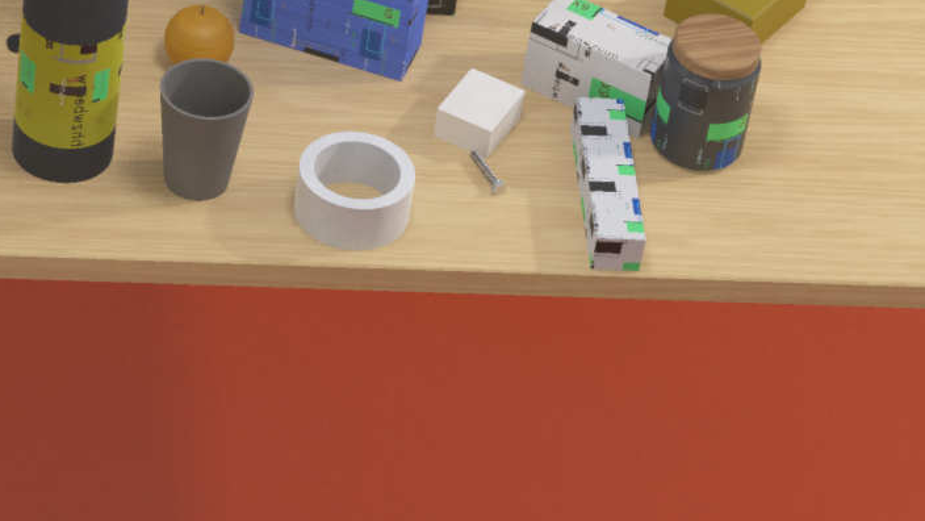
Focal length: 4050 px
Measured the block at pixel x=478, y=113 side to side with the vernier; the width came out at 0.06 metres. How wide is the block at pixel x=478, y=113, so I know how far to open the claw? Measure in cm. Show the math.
Actual size ≈ 6.0 cm (given)
There's nothing to calculate: the width is 6.0 cm.
